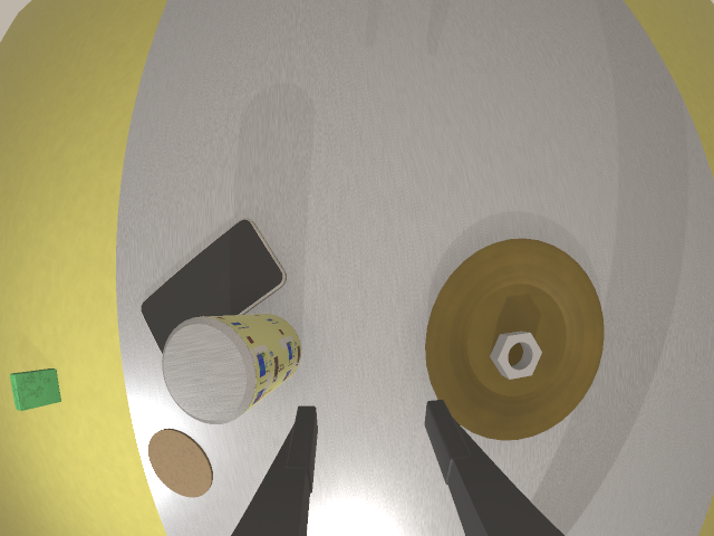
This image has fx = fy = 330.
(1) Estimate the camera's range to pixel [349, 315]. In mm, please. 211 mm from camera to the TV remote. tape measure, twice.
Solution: around 288 mm
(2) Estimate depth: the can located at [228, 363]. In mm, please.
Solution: around 167 mm
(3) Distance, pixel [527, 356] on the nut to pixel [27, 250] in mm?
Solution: around 2129 mm
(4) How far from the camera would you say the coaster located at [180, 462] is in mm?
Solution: around 275 mm
